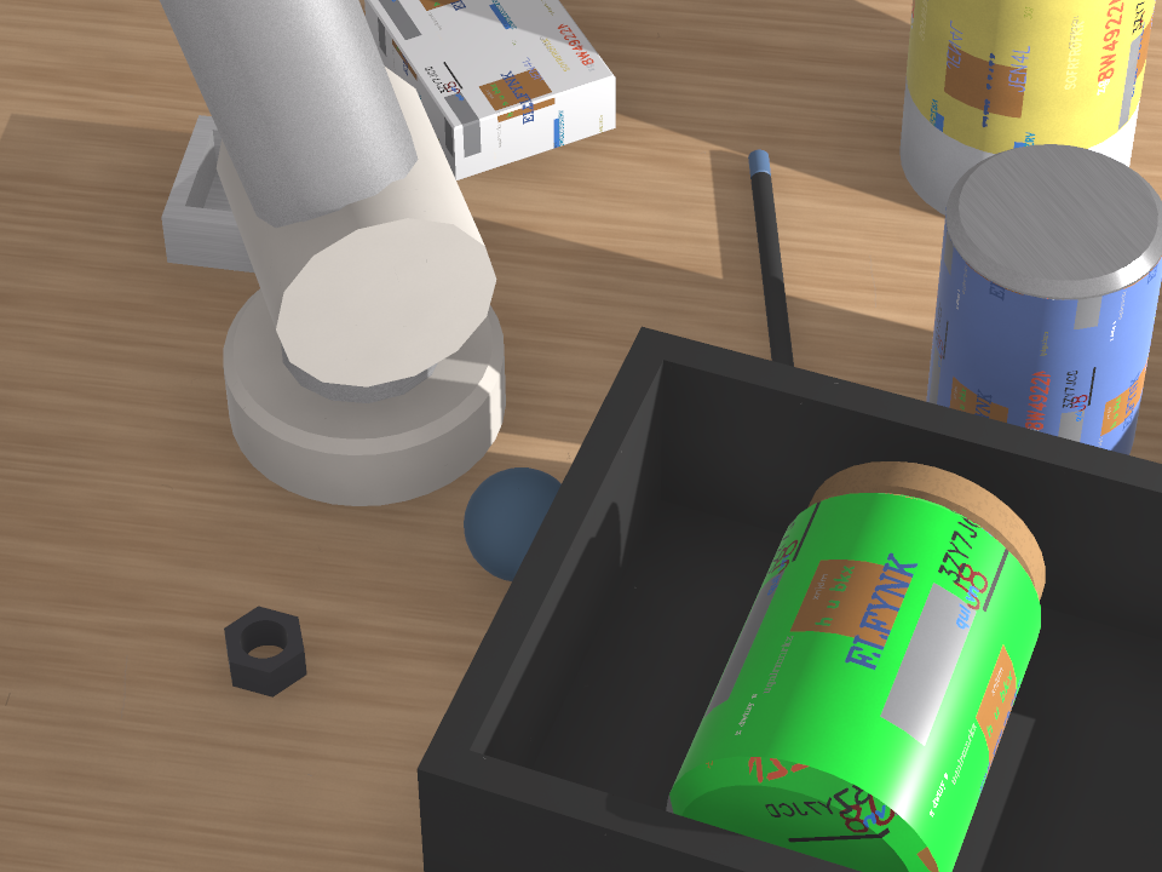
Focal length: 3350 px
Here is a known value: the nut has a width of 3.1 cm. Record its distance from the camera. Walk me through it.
Physical span = 3.1 cm, as given
Edges: (228, 657), (303, 645)
Span in pixels = sqrt((303 - 228)^2 + (657 - 645)^2) = 76 px
Depth = focal length * physical span / span in pixels = 3350 * 3.1 / 76 = 136.6 cm
